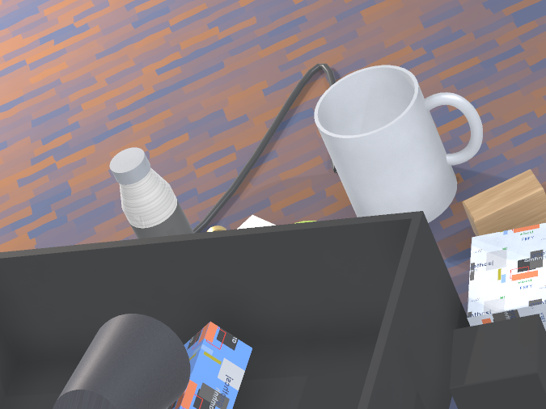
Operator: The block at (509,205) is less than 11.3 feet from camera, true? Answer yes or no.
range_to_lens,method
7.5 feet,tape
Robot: Yes.
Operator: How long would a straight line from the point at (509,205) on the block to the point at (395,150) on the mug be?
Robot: About 0.4 feet.
